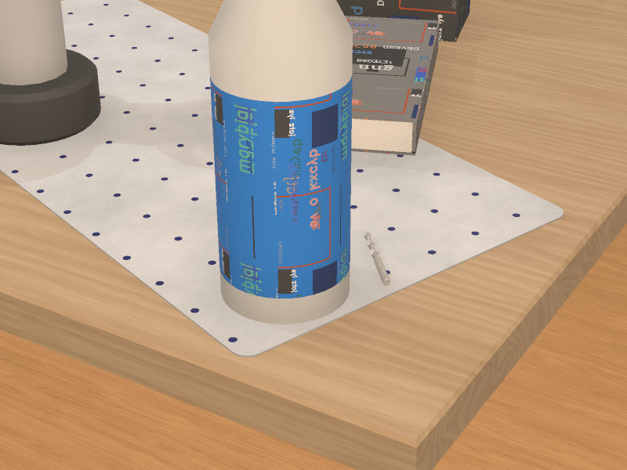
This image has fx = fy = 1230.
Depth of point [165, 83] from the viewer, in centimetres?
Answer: 86.6 centimetres
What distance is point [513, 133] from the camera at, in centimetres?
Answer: 79.4 centimetres
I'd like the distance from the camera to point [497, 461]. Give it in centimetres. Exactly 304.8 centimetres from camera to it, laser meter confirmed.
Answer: 304.8 centimetres
